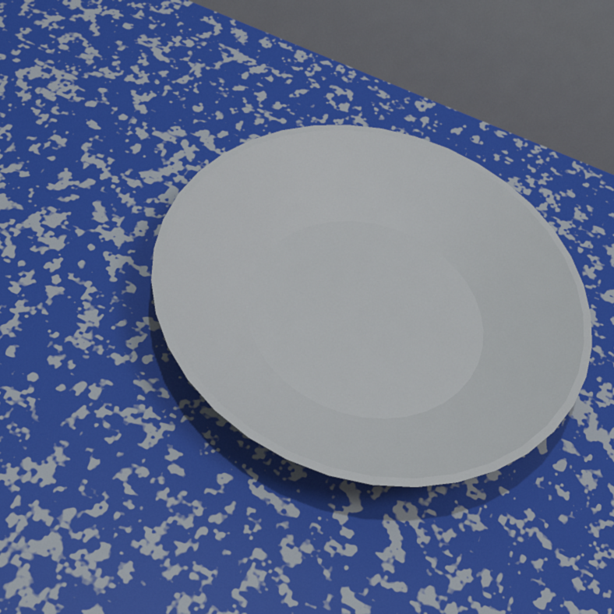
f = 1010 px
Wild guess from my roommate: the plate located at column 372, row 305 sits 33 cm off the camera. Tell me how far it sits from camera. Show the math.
Real span: about 16.0 cm
Endpoints: (161, 225), (581, 386)
Apparent span = sqrt((581 - 161)^2 + (386 - 225)^2) = 450 px
Distance = focal length * real span / apparent span = 1010 * 16.0 / 450 = 35.9 cm
